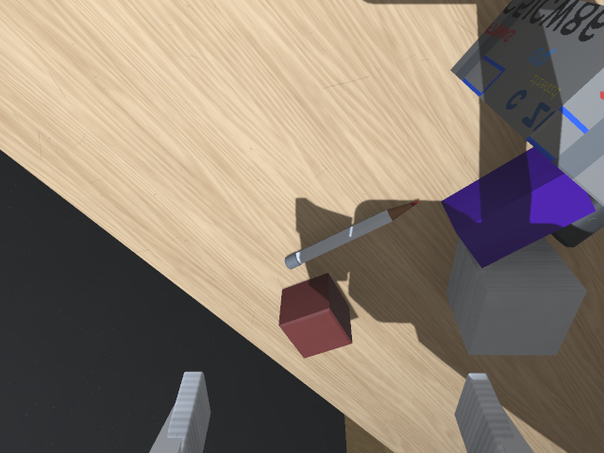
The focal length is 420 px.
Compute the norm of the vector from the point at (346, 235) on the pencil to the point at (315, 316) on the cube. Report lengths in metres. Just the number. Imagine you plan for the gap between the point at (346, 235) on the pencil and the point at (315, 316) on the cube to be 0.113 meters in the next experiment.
0.054
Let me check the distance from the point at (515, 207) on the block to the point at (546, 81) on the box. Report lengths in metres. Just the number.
0.088
